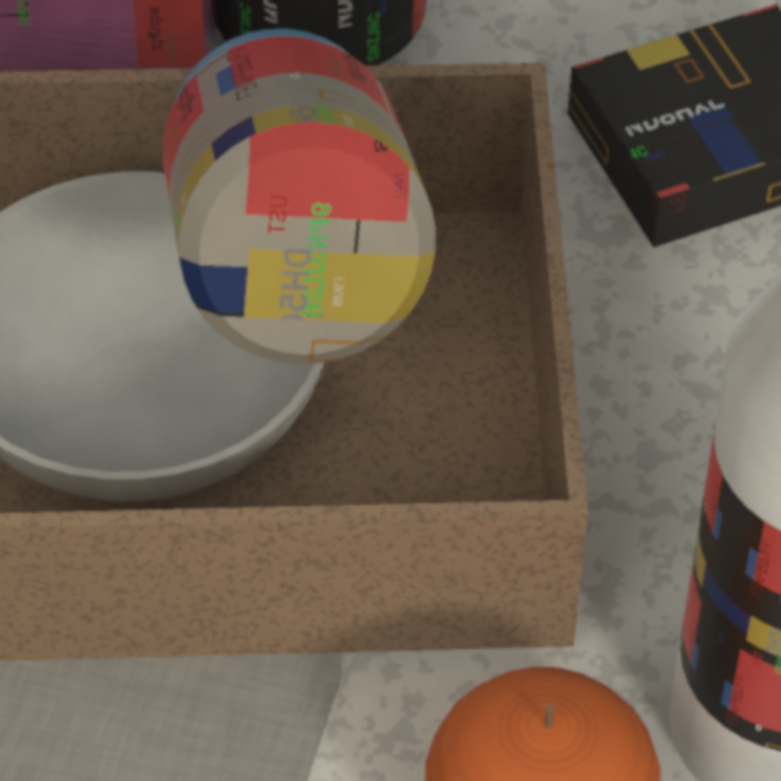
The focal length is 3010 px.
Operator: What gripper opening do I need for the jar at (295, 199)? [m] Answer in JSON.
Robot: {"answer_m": 0.077}
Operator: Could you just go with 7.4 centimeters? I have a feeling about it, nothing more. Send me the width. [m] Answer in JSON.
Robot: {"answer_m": 0.077}
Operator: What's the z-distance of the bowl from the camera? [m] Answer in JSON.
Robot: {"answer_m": 1.078}
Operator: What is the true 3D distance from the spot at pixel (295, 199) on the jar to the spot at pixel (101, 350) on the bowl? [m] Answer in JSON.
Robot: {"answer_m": 0.171}
